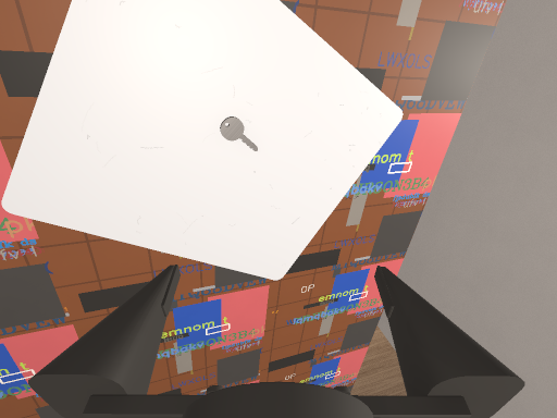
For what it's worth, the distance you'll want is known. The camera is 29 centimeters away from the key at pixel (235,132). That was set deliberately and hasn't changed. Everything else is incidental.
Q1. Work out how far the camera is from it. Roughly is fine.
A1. 29 centimeters

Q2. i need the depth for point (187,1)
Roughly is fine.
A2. 23 centimeters

